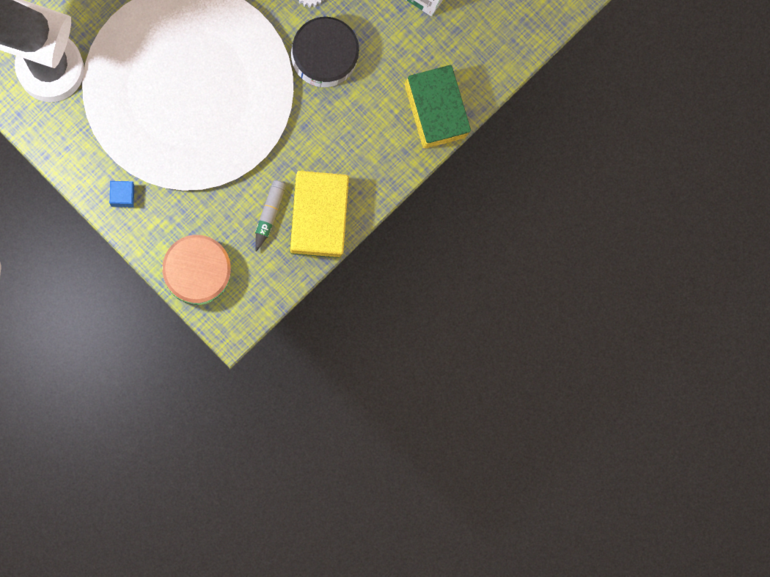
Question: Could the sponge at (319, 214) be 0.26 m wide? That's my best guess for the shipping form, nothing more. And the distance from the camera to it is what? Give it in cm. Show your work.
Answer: Actual size: about 6.6 cm
Opposite edges: (292, 212), (345, 216)
Apparent size = sqrt((345 - 292)^2 + (216 - 212)^2) = 53 px
Focal length: about 1370 px
Depth = focal length * actual size / apparent size = 1370 * 6.6 / 53 = 170.6 cm
